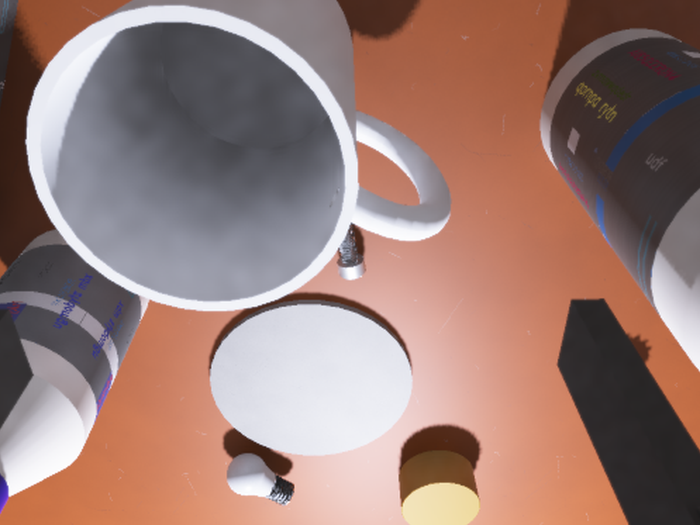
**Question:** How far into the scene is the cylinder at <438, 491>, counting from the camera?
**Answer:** approx. 342 millimeters

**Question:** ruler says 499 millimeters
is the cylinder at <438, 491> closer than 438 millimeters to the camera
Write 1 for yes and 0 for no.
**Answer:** 0

